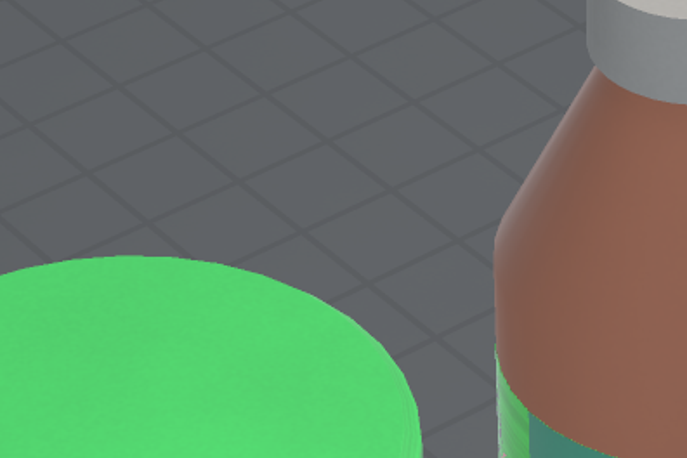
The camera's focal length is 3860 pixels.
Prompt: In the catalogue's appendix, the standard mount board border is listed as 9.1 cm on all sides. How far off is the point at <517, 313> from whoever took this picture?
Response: About 51.7 cm.

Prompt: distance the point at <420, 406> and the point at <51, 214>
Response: About 9.1 cm.

